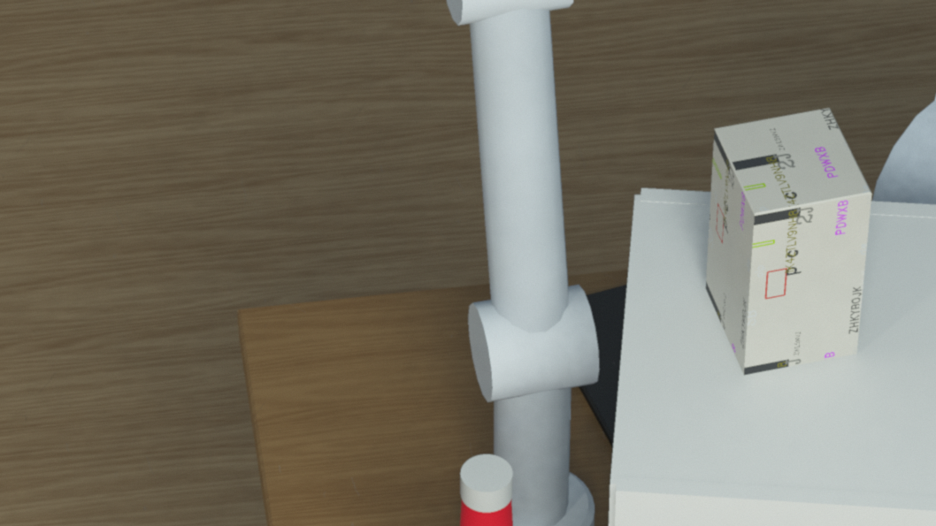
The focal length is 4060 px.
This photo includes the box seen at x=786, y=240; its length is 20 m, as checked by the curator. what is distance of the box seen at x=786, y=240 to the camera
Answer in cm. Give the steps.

20 m can't be right, so I'll go by the picture.
True size: about 14.5 cm
Edges: (781, 367), (795, 114)
Apparent size = sqrt((795 - 781)^2 + (367 - 114)^2) = 253 px
Depth = focal length * true size / apparent size = 4060 * 14.5 / 253 = 232.7 cm
